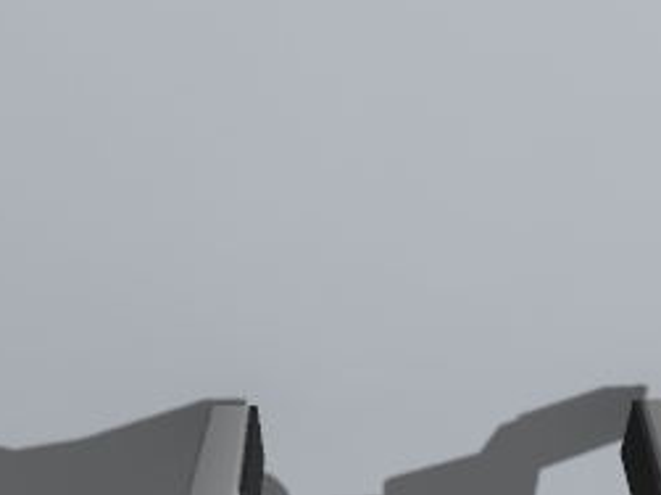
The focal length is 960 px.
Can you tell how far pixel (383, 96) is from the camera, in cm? 11.3 centimetres
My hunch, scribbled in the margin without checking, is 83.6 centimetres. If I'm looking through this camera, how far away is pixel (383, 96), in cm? 11.3 centimetres
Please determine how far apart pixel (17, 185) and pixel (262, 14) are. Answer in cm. 3.9 centimetres
